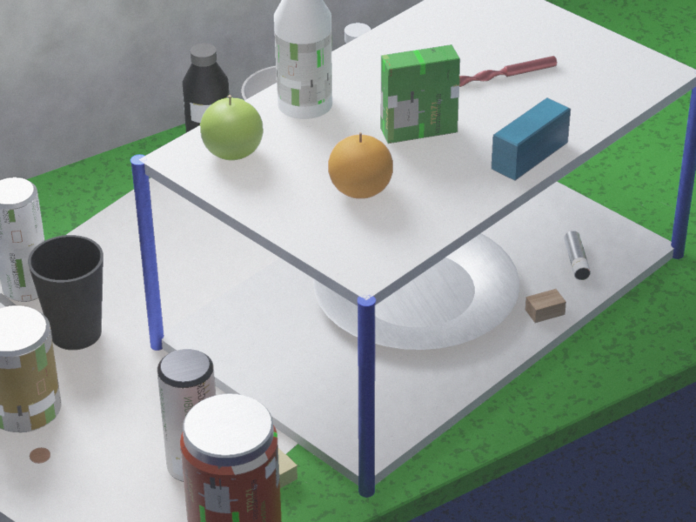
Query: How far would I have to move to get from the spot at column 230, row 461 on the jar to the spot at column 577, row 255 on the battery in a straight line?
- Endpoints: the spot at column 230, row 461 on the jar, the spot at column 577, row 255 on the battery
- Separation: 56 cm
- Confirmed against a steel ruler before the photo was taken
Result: 56 cm
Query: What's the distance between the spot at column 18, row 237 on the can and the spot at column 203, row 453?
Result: 44 cm
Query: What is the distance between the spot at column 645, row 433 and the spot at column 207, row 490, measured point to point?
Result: 150 cm
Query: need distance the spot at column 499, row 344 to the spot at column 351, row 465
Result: 24 cm
